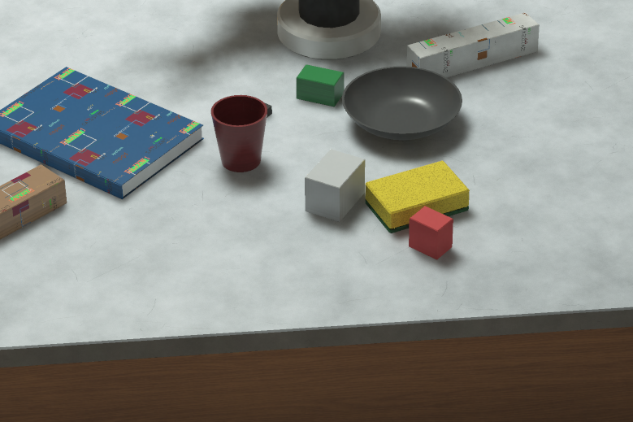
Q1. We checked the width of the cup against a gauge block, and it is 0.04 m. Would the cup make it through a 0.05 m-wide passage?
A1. Yes.

